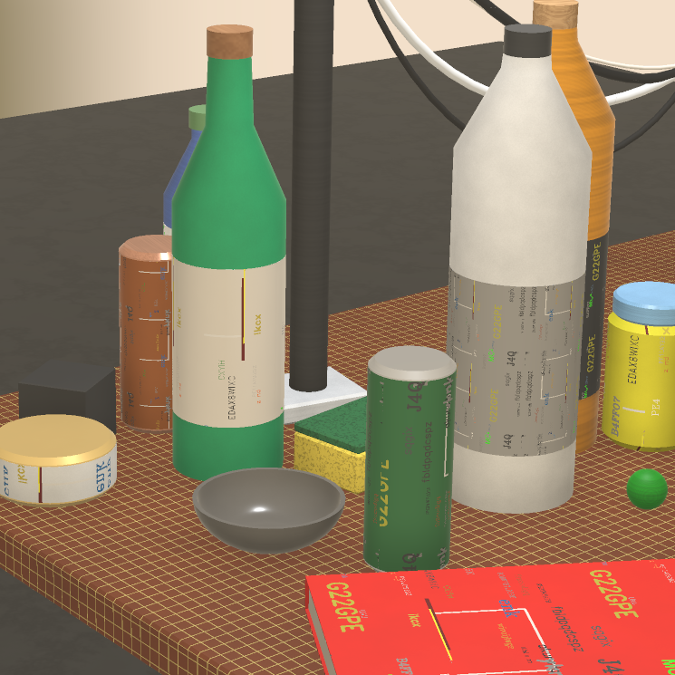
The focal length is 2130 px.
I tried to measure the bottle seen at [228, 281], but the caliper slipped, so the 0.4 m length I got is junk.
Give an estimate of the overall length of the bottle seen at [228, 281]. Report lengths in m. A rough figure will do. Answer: 0.3 m.
